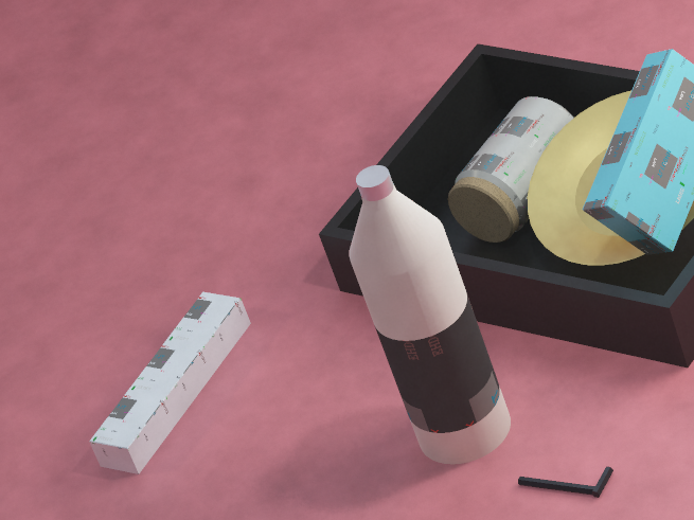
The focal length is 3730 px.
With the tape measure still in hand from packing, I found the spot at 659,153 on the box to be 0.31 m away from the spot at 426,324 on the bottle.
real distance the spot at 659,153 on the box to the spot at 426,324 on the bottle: 0.31 m
